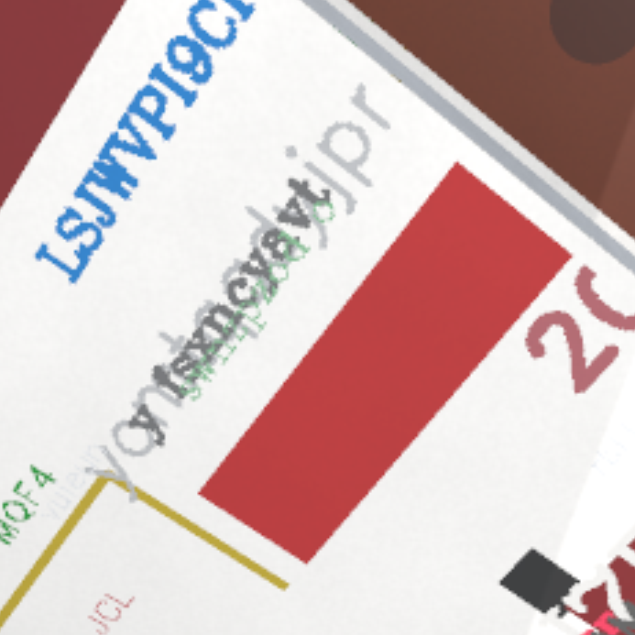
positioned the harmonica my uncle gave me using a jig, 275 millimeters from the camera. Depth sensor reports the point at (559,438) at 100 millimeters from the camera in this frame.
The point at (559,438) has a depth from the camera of 100 millimeters.
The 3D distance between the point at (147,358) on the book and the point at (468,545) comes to 37 millimeters.
